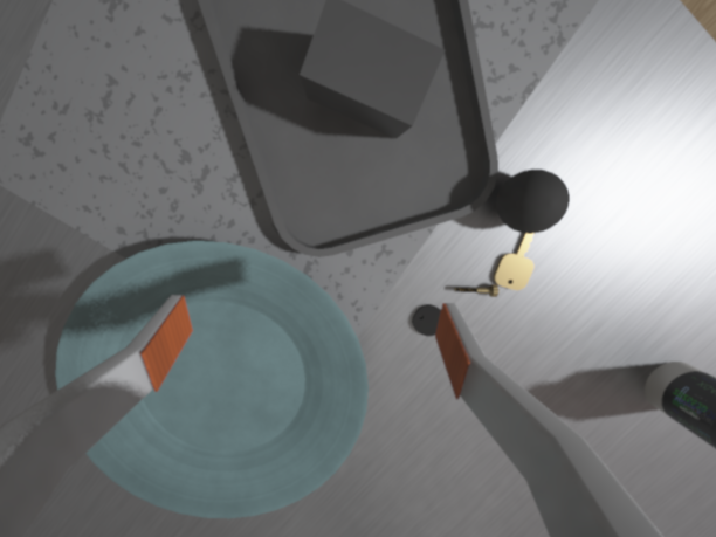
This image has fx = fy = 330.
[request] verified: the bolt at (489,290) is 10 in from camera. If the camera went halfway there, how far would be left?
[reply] 5 in
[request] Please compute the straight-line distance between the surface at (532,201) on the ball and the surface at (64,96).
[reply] 12.2 in
